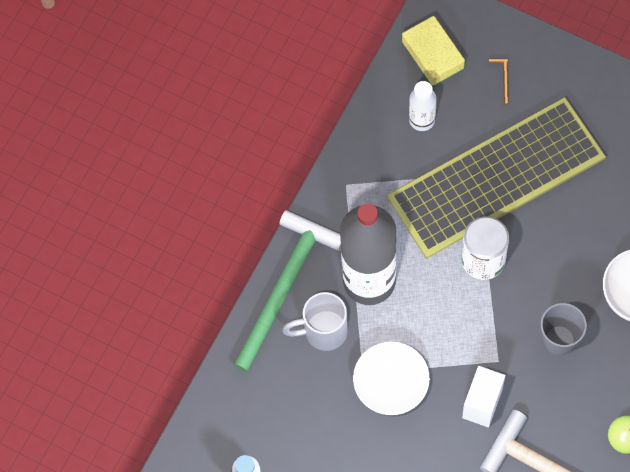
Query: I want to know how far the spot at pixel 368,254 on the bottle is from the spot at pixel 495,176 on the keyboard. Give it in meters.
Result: 0.38 meters
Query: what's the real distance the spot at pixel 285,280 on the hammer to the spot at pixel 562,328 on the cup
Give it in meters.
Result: 0.47 meters
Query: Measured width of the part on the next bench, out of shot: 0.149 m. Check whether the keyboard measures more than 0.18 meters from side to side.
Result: no
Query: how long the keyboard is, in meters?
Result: 0.36 meters
